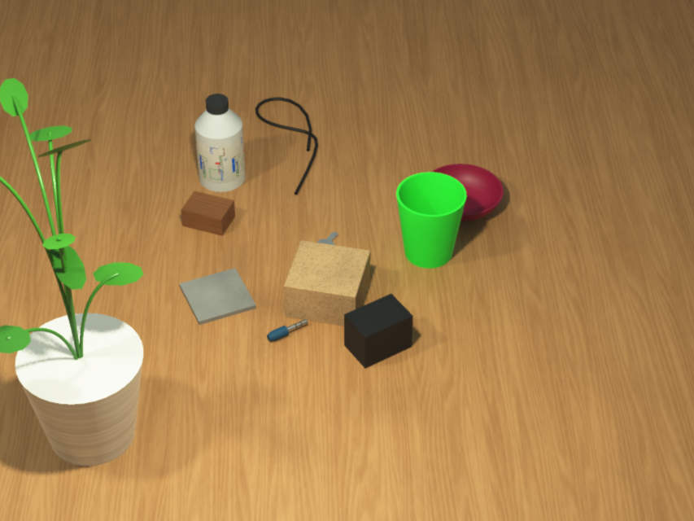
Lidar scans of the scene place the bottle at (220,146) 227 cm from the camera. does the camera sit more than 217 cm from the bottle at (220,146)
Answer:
yes
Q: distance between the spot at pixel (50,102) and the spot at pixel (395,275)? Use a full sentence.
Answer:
Between the spot at pixel (50,102) and the spot at pixel (395,275), the distance is 72 cm.
